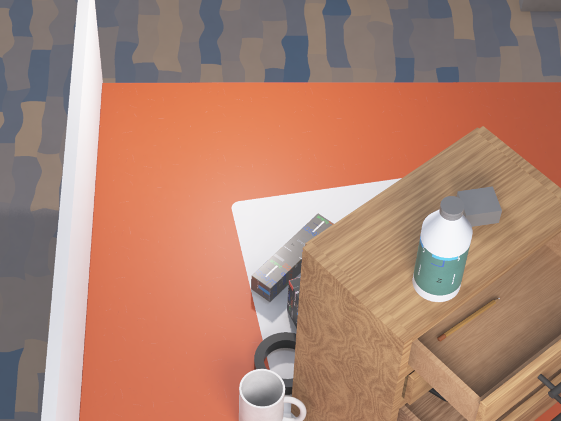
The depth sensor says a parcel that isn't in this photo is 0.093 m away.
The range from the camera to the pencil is 1.94 m.
